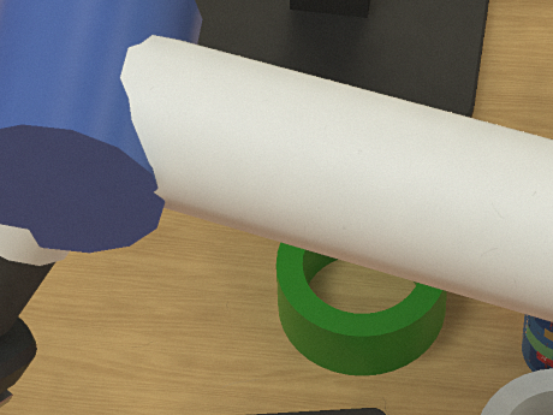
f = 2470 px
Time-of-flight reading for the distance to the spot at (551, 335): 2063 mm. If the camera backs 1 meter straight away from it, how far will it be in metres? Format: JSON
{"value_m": 3.063}
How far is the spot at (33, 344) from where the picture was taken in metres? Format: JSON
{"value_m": 1.57}
